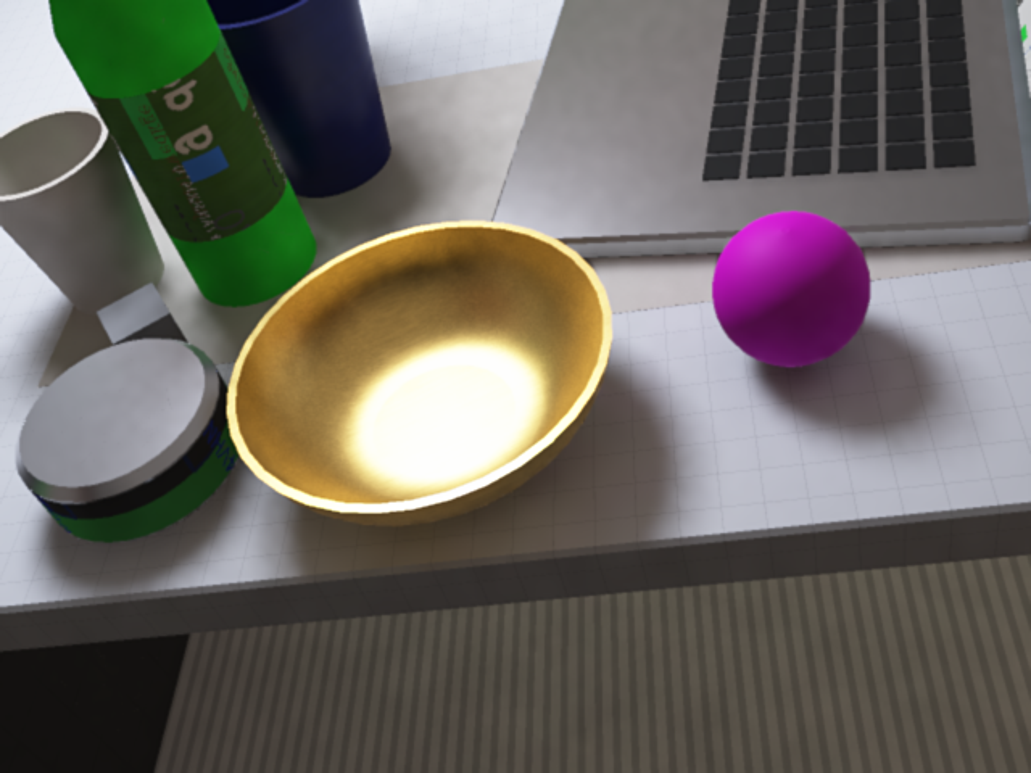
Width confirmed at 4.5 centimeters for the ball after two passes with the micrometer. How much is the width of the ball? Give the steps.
Real span ≈ 4.5 cm, as given
So the width is 4.5 cm.
